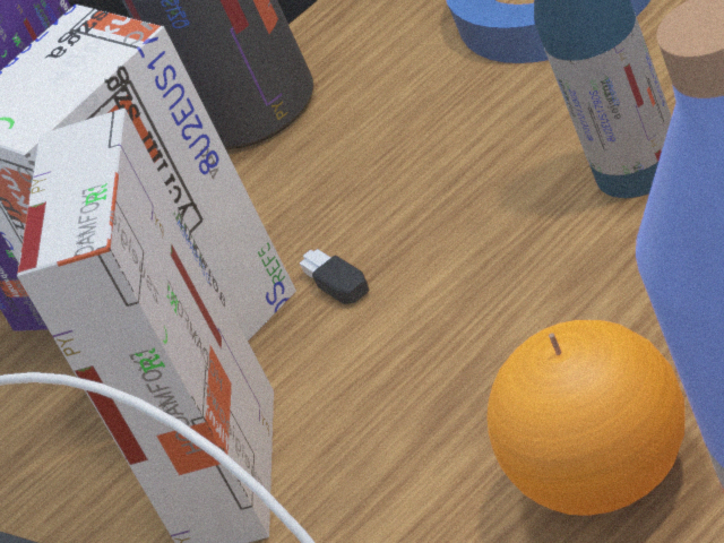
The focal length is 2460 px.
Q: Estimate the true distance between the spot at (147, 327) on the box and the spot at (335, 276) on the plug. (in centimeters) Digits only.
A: 19.9
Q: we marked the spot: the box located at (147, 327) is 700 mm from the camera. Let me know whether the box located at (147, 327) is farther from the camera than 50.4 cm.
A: Yes
